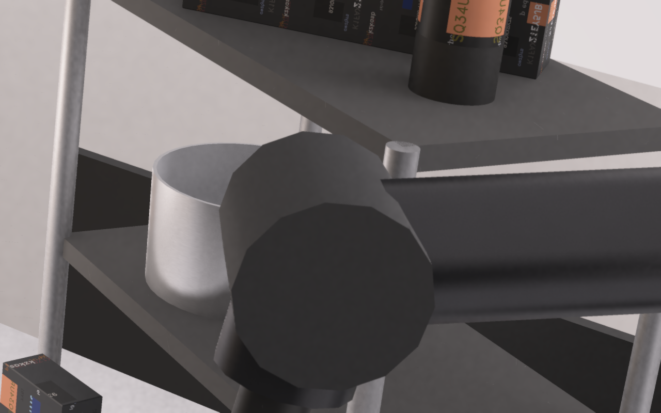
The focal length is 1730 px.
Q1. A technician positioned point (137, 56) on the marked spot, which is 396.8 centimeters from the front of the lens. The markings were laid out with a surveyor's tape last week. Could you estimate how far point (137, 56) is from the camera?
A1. 396.8 centimeters

